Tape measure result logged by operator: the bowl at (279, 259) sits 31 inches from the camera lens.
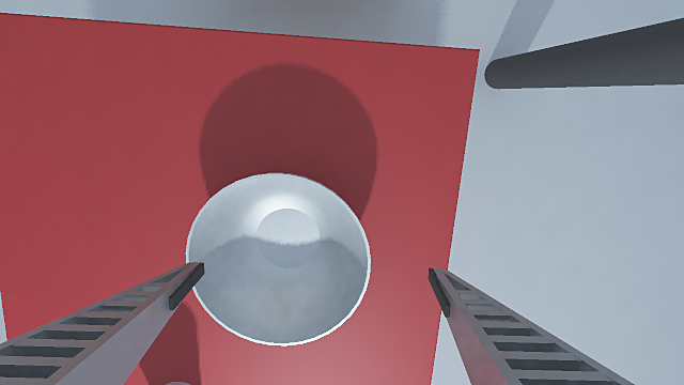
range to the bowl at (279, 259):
31 inches.
